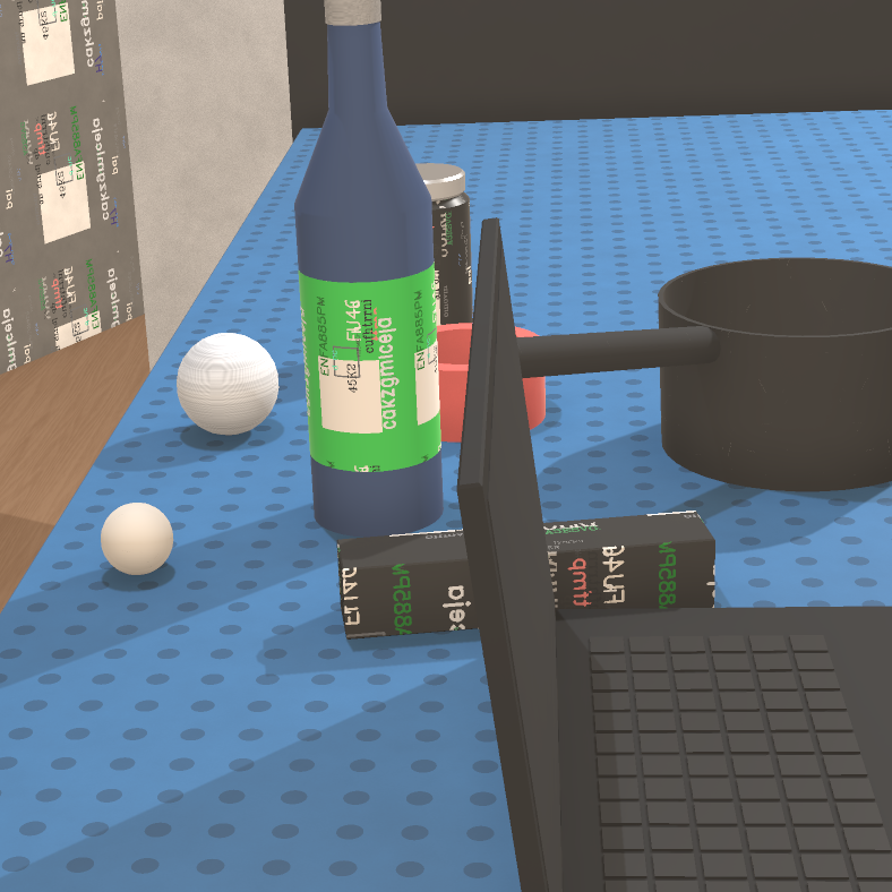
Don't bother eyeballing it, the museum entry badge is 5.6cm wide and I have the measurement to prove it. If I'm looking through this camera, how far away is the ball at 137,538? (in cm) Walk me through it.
Actual size ≈ 3.9 cm
Edges: (101, 538), (172, 538)
Size in the image = 172 - 101 = 71 px
Focal length ≈ 1930 px
Distance from the camera = focal length × actual size / size in the image = 1930 × 3.9 / 71 = 106.0 cm
